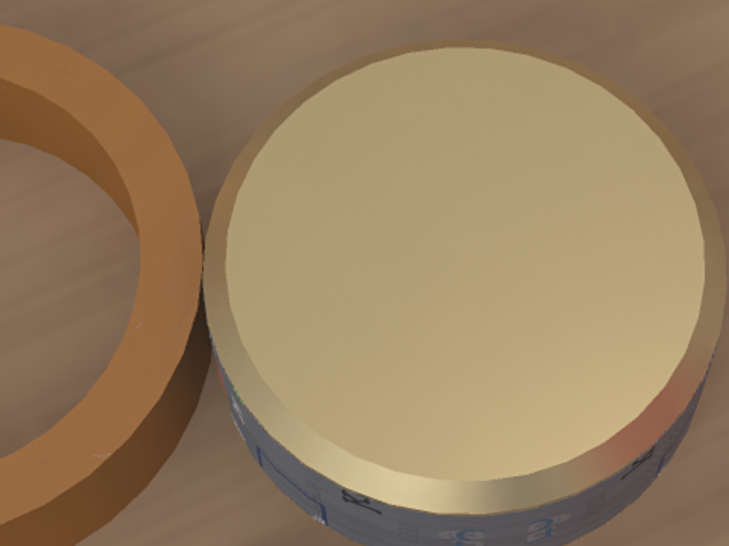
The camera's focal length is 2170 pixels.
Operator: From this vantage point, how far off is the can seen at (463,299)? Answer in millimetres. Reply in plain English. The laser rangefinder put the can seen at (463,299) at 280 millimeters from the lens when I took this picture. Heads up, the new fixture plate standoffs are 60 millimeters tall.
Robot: The stated value is 280 millimeters.
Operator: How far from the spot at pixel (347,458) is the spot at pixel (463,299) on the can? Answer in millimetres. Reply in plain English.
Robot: Straight line: 26 millimeters.
